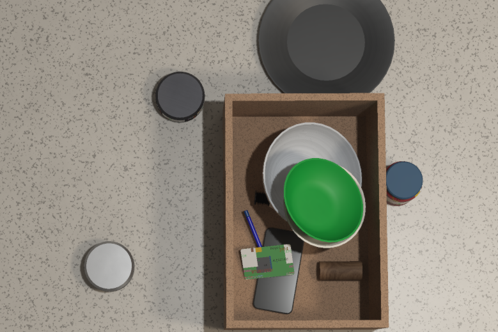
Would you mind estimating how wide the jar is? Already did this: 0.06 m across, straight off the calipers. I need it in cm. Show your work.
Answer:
Real size = 6.0 cm (from the question)
There's nothing to calculate: the width is 6.0 cm.
